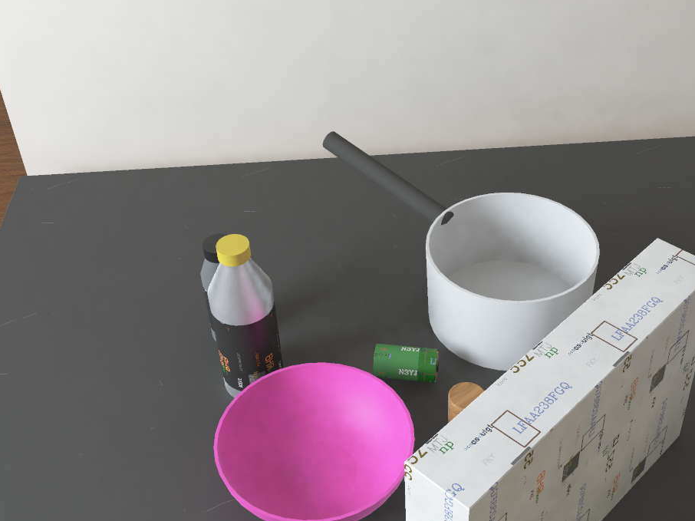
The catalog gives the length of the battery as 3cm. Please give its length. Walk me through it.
True span = 3.0 cm (given)
So the length is 3.0 cm.
